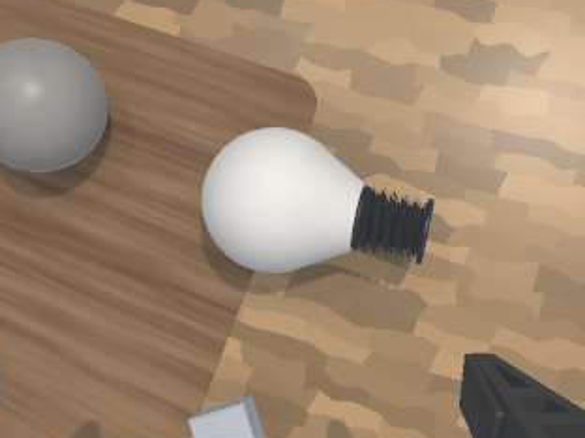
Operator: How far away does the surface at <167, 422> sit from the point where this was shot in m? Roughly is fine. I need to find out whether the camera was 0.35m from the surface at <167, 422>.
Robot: About 0.27m
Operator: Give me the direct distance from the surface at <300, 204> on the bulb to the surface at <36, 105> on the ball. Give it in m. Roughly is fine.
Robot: About 0.11m
